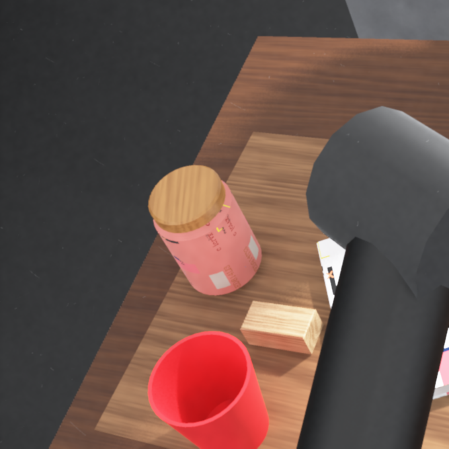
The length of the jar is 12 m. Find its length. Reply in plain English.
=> I think there's been a mix-up: it looks like 12 cm, not 12 m.
